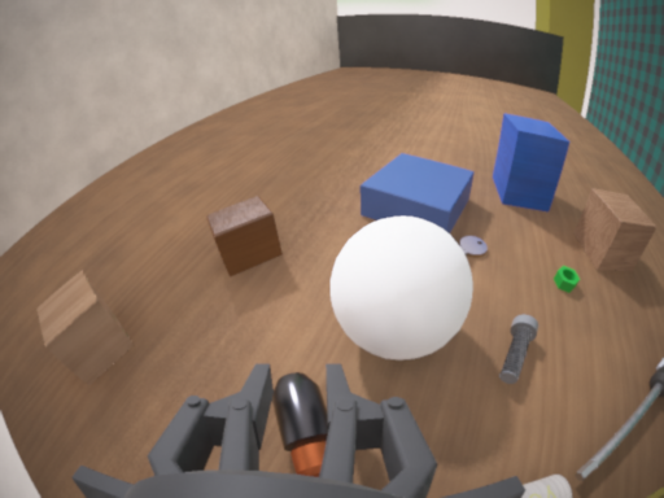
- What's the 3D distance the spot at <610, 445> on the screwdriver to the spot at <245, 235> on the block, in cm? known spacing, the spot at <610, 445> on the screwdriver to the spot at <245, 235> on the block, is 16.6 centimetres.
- 16.6 centimetres
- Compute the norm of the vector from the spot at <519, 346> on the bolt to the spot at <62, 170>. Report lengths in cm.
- approx. 42 centimetres
